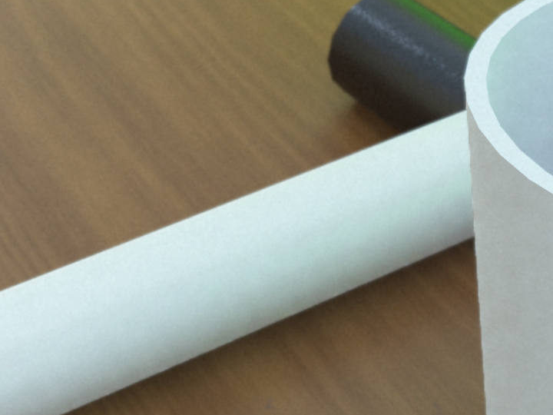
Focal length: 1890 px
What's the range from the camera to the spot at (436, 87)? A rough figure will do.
41 cm

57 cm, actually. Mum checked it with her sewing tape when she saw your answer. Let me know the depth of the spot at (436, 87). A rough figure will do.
57 cm

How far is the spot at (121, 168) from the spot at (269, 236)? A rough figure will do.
10 cm

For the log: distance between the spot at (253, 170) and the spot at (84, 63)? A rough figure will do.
9 cm

